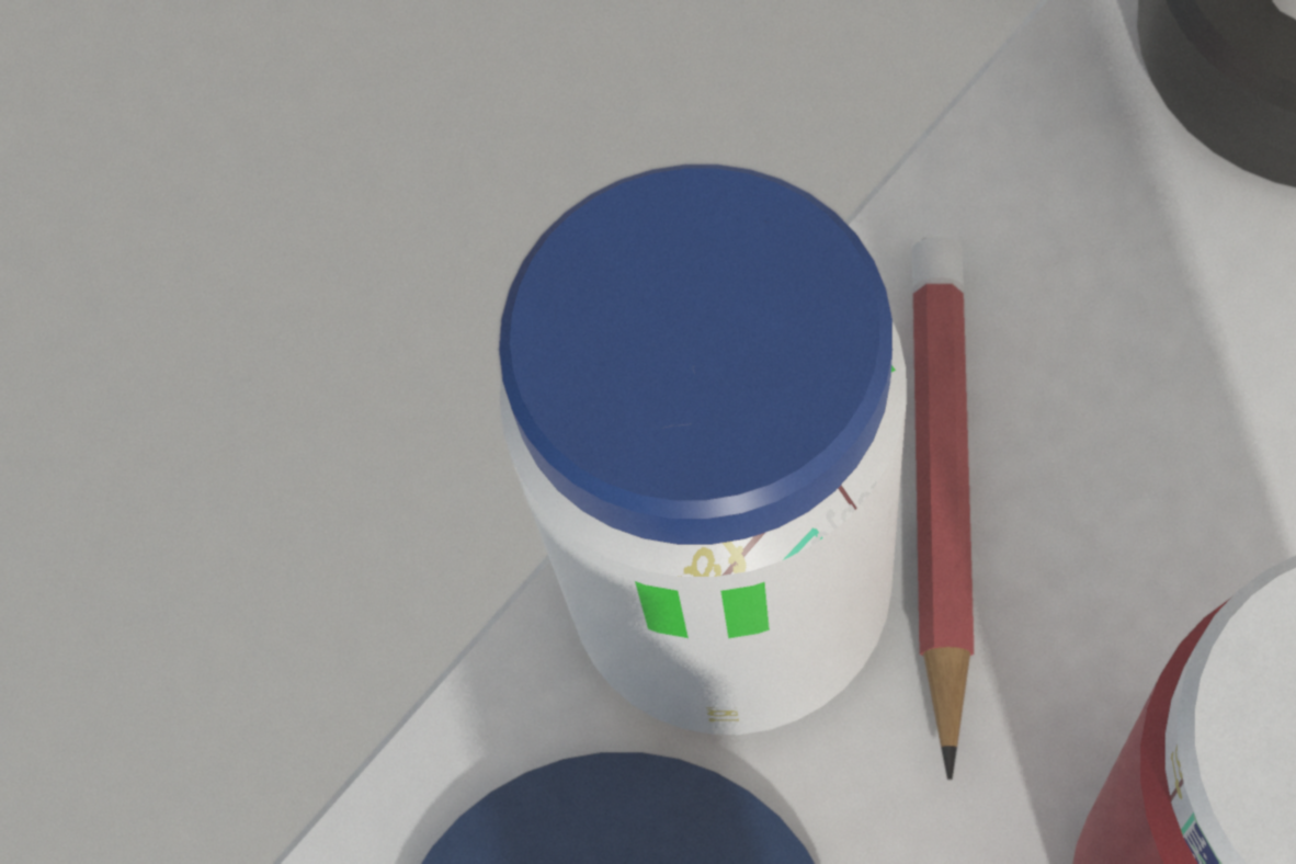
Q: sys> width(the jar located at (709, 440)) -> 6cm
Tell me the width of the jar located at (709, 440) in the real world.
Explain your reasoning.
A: True size = 6.0 cm (as stated)
Answer: 6.0 cm
